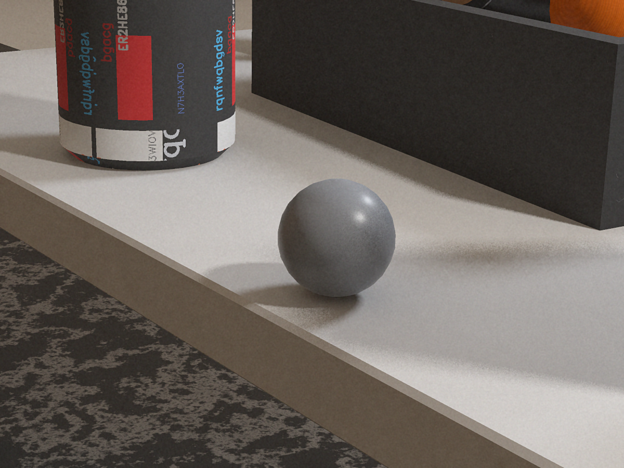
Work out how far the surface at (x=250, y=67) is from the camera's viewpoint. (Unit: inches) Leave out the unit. 32
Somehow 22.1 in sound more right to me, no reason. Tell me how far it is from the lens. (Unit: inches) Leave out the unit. 32
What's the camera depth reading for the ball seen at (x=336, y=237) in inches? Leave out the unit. 15.5
